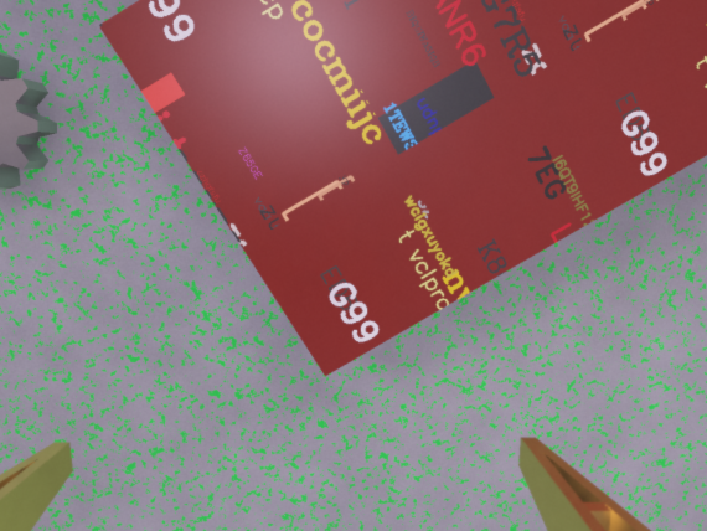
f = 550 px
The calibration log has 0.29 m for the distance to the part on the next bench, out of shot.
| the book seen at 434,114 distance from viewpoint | 0.17 m |
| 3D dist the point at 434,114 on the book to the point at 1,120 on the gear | 0.14 m |
